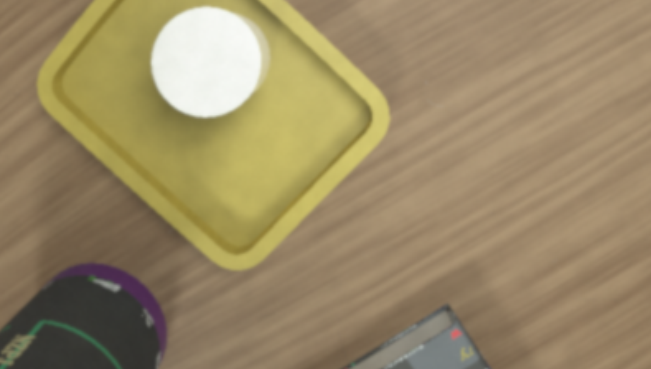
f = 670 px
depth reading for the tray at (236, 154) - 25 cm.
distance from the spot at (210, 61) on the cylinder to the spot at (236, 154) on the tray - 6 cm.
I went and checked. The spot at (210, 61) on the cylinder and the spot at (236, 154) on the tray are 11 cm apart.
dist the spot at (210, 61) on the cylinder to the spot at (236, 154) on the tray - 11 cm.
